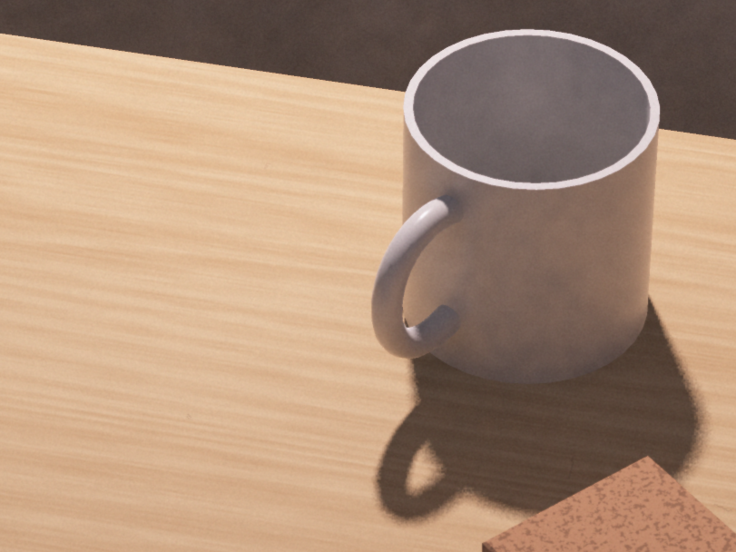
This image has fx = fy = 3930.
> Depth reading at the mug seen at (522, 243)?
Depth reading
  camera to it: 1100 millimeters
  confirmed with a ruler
1100 millimeters
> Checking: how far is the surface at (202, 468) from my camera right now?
1108 millimeters
